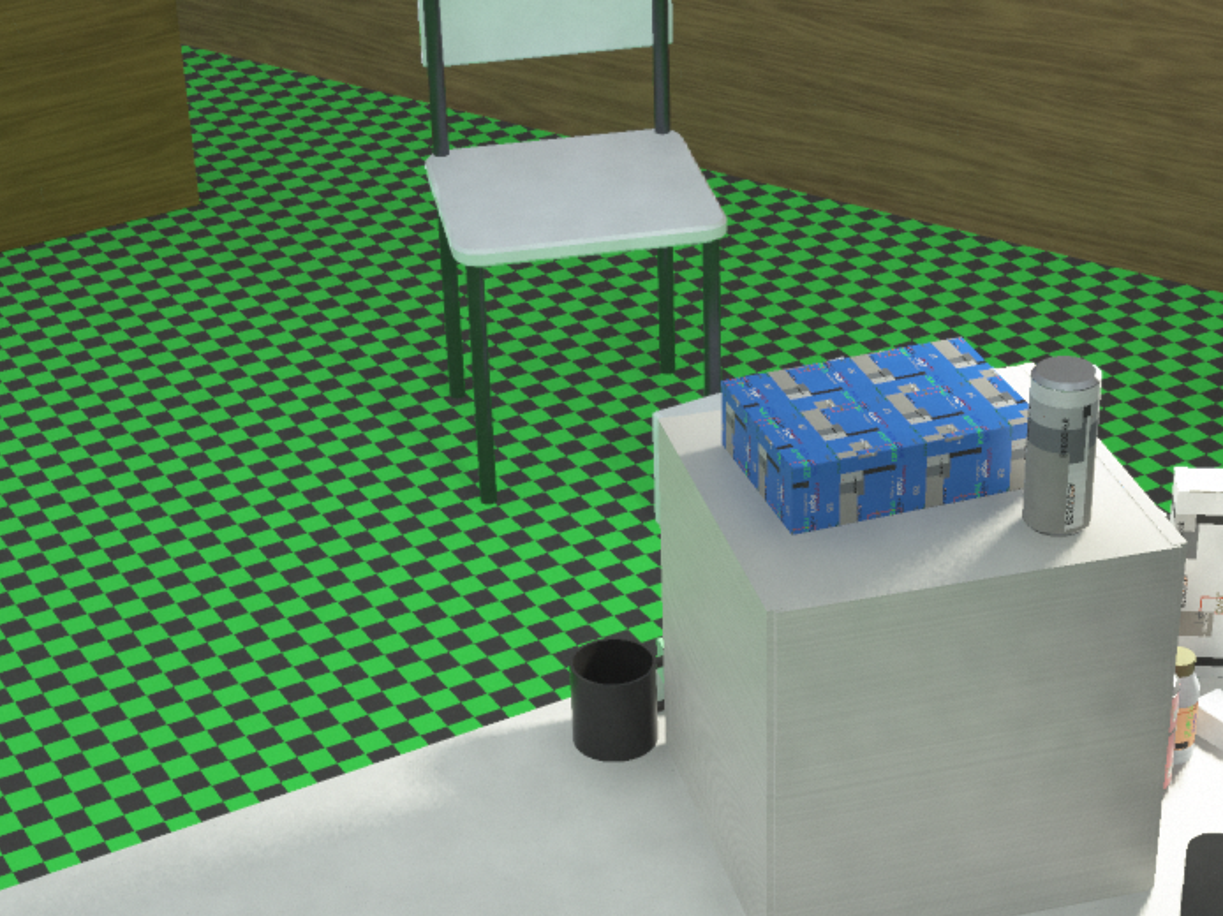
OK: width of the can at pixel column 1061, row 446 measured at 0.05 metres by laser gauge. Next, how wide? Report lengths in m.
0.05 metres
